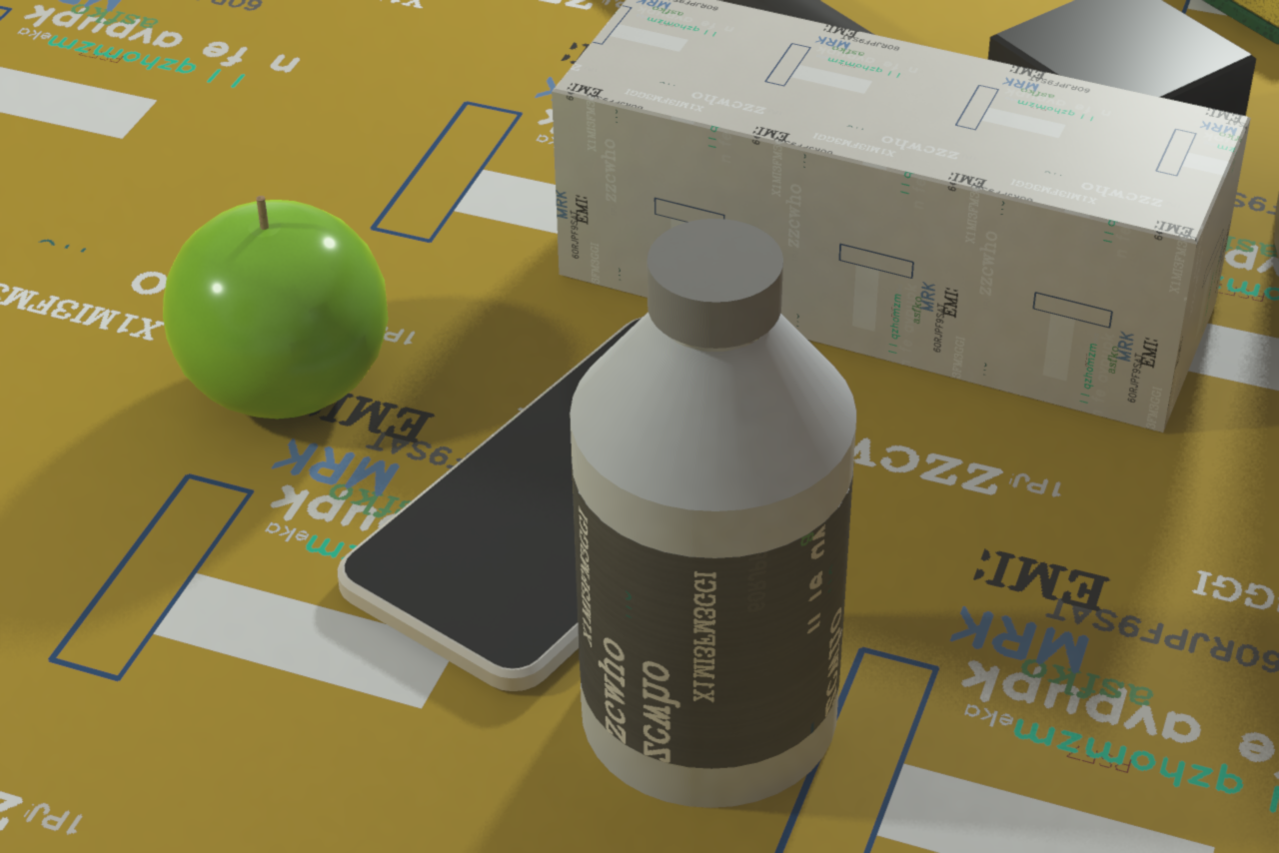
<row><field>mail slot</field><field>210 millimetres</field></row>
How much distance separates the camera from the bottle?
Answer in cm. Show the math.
Physical size ≈ 6.4 cm
Endpoints: (574, 513), (849, 513)
Size in the image = 849 - 574 = 275 px
Focal length ≈ 2440 px
Distance = focal length × physical size / size in the image = 2440 × 6.4 / 275 = 56.8 cm
